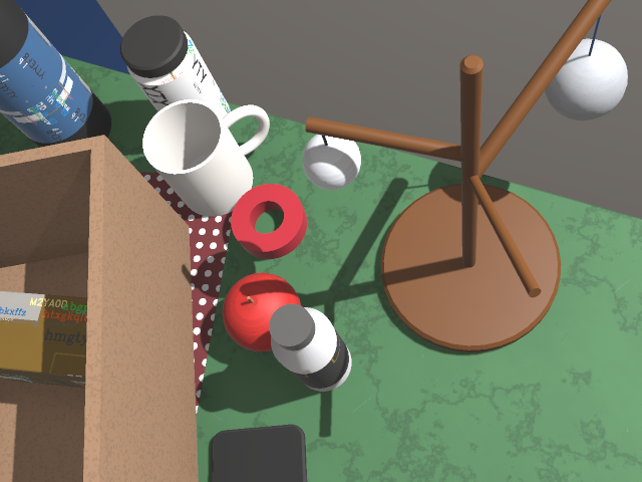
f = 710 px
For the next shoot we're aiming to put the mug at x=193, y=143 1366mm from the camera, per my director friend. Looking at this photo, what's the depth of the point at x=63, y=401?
625mm

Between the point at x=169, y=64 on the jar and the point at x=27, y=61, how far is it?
121mm

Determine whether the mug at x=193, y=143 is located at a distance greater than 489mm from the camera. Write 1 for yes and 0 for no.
1

